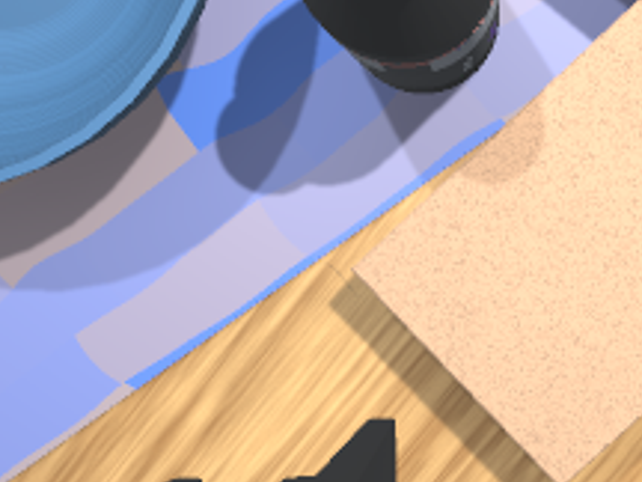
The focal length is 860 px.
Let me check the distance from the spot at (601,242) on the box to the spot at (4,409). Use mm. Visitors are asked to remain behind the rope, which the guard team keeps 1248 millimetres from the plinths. 212 millimetres
